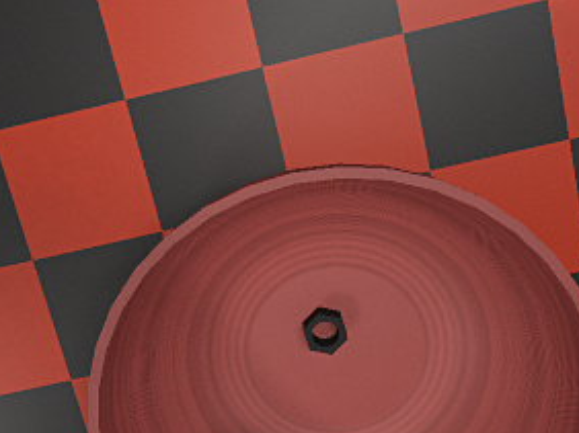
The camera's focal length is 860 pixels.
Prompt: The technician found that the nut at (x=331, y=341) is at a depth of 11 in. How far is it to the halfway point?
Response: 5.5 in

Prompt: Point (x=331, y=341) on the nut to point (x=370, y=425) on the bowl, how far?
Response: 1.4 in

